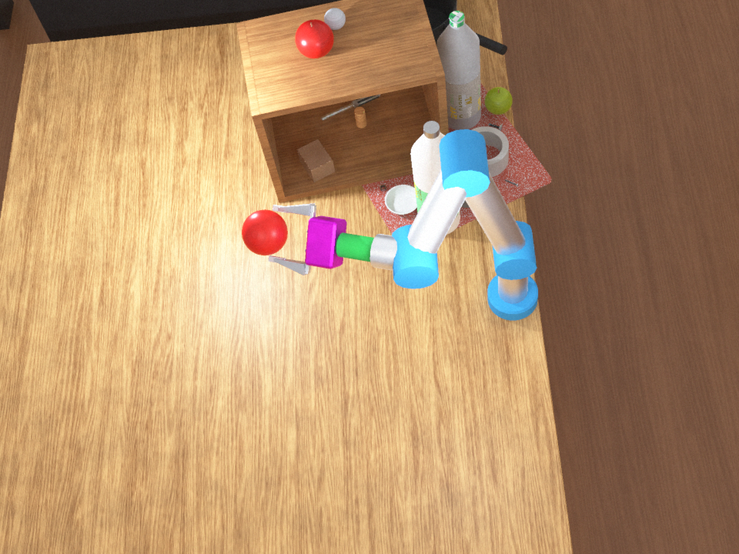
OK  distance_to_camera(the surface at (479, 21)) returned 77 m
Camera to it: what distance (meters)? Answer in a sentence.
77 m can't be right. It looks like about 2.55 m.
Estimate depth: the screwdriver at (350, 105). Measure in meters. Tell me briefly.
Depth: 2.42 m.
